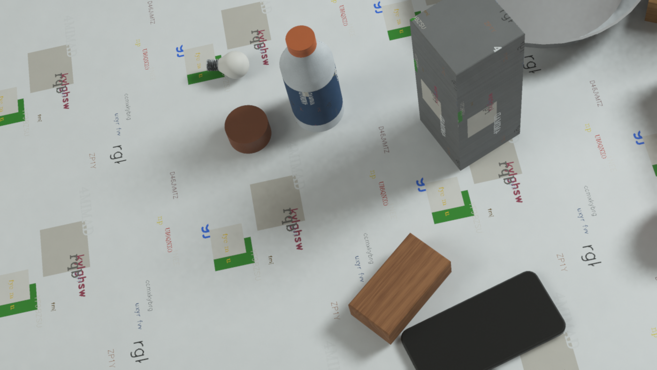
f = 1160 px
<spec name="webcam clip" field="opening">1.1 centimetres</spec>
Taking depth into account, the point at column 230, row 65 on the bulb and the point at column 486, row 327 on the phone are 41 centimetres apart.
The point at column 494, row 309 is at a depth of 115.5 centimetres.
